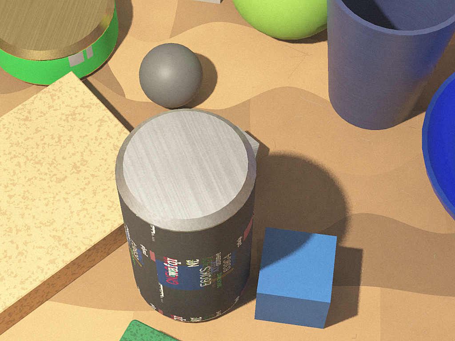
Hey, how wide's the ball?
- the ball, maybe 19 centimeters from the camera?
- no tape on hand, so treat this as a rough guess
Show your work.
Distance: about 58.4 cm
Edge pixels: (142, 60), (199, 89)
Size in pixels = sqrt((199 - 142)^2 + (89 - 60)^2) = 64 px
Focal length: about 960 px
True size = distance * size in pixels / focal length = 58.4 * 64 / 960 = 3.9 cm
